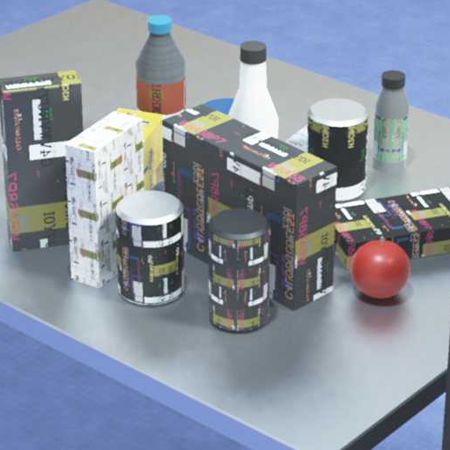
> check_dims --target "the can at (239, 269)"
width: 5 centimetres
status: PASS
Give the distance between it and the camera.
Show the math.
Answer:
Actual size: about 5.0 cm, as given
Edge pixels: (209, 270), (269, 270)
Apparent size = 269 - 209 = 60 px
Focal length: about 1760 px
Distance from the camera = focal length * actual size / apparent size = 1760 * 5.0 / 60 = 146.7 cm
